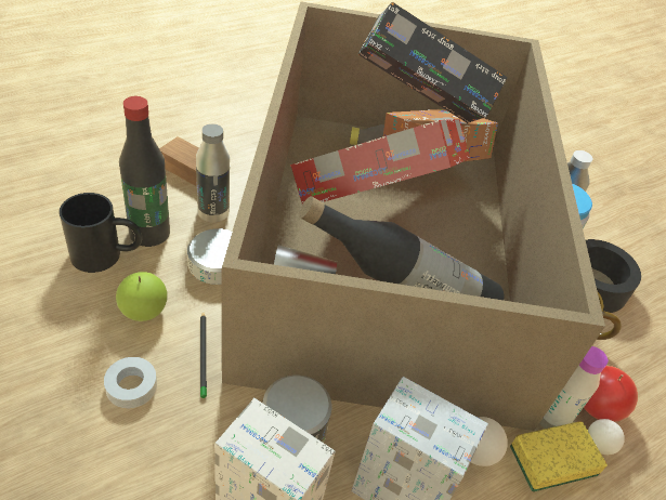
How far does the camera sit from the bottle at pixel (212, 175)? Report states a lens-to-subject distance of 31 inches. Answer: 31 inches
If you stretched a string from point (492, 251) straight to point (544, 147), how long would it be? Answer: 6.2 inches
